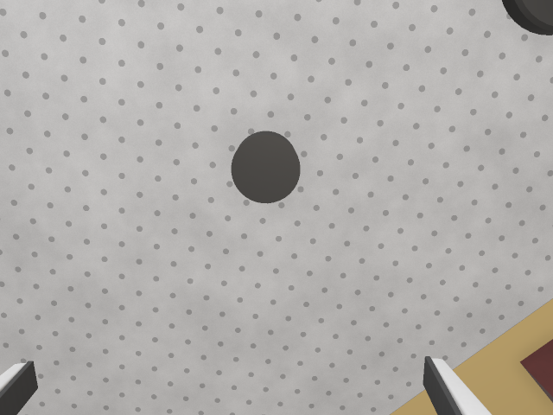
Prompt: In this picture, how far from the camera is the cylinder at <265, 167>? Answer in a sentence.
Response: It's roughly 34.2 cm from the lens.

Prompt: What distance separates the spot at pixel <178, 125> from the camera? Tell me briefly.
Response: About 36.9 cm from the camera.

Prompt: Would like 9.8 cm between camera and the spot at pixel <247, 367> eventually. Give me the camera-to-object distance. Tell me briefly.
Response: About 42.3 cm.

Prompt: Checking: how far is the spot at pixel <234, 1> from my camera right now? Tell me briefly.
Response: About 34.7 cm from the camera.

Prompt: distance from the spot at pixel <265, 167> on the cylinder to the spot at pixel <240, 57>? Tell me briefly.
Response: Somewhere around 9.1 cm.

